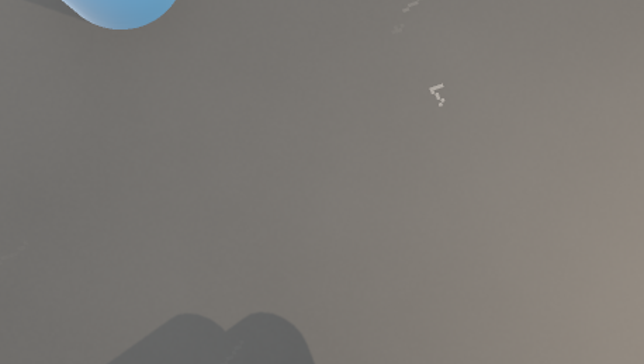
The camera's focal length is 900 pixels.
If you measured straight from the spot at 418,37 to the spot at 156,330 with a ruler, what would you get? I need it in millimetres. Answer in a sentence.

From the spot at 418,37 to the spot at 156,330 it is 66 mm.

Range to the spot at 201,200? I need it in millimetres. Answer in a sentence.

The distance from the camera to the spot at 201,200 is 152 mm.

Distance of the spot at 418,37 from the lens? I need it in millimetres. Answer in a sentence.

Seen from the camera, the spot at 418,37 lies at a depth of 153 mm.

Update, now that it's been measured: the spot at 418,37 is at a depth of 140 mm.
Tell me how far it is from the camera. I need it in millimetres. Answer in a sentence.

The depth of the spot at 418,37 is 140 mm.

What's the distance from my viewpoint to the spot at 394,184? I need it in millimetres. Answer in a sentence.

The camera depth at the spot at 394,184 is 139 mm.

